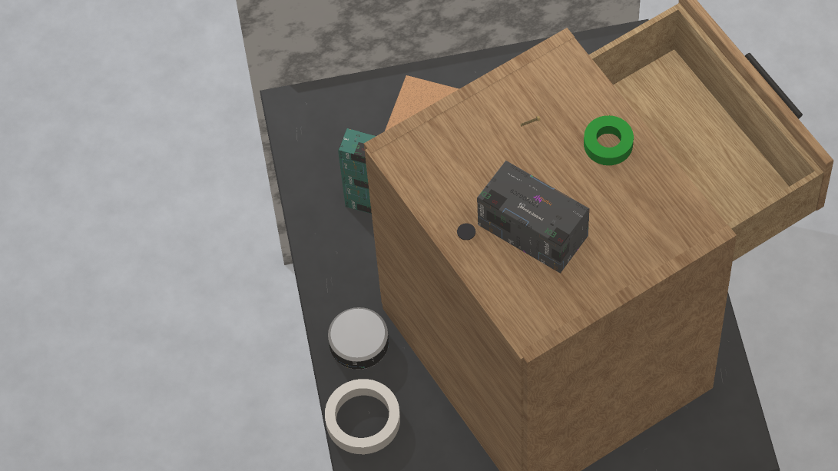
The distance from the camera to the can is 348 cm.
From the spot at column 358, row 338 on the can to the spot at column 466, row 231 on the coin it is 45 cm.
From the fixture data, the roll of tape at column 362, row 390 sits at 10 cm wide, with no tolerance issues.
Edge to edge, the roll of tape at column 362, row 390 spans 10 cm.
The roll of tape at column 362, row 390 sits 333 cm from the camera.
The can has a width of 8 cm.
